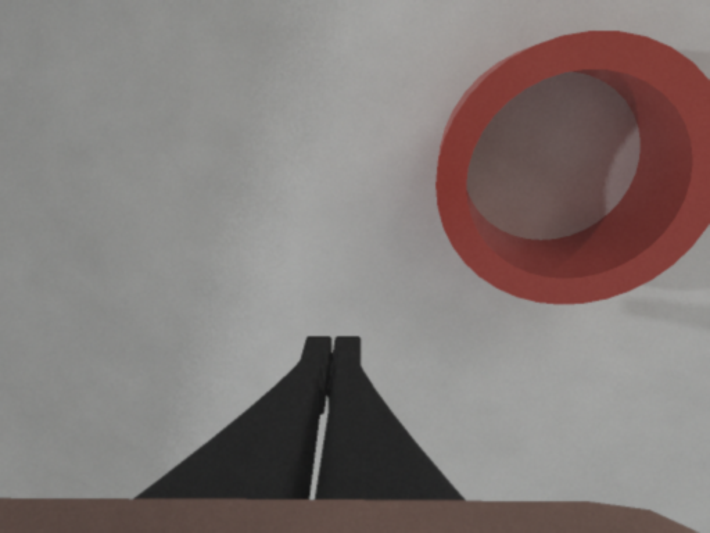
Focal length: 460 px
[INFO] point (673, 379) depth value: 0.24 meters
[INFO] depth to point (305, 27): 0.21 meters
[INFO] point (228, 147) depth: 0.238 meters
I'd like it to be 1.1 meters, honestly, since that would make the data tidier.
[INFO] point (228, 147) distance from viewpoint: 0.238 meters
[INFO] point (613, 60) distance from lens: 0.152 meters
